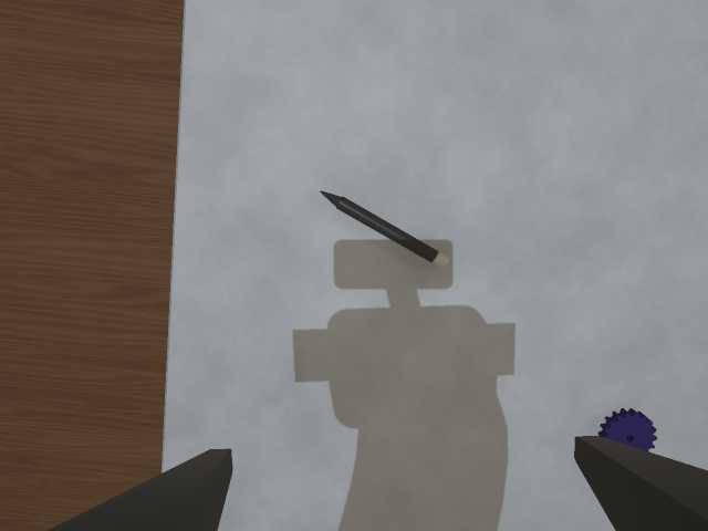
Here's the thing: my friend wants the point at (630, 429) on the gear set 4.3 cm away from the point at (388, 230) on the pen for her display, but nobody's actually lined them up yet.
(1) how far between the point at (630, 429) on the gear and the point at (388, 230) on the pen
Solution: 24.7 cm
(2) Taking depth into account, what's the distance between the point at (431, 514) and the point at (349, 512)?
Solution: 6.8 cm
